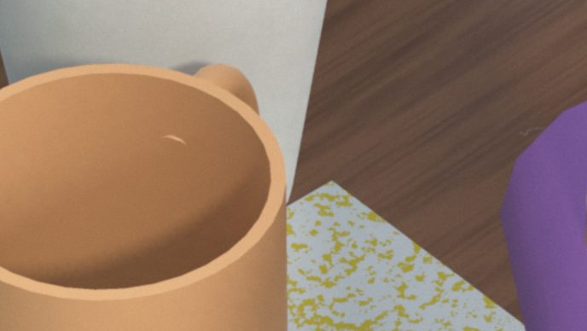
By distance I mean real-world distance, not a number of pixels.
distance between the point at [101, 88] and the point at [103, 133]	0.5 inches
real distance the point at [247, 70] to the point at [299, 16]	0.7 inches
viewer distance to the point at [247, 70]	35.5 inches
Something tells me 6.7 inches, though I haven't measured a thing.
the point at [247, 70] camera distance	35.5 inches
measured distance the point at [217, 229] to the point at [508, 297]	4 inches
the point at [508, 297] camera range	36.8 inches
